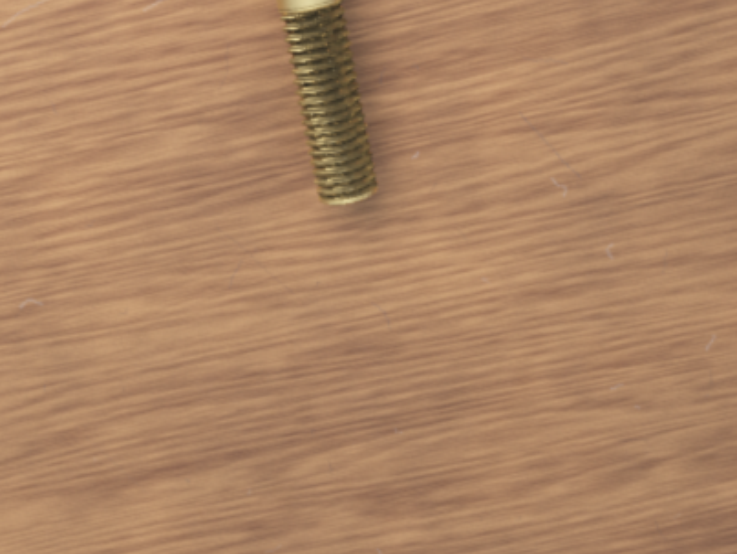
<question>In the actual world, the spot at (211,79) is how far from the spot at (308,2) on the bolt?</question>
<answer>Close to 0.047 meters.</answer>
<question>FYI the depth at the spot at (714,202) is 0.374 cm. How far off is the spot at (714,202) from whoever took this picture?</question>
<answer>It looks closer to 0.374 meters, so I'd double-check that 0.374 cm.</answer>
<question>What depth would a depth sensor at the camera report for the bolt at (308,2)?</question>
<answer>It's roughly 0.31 meters from the lens.</answer>
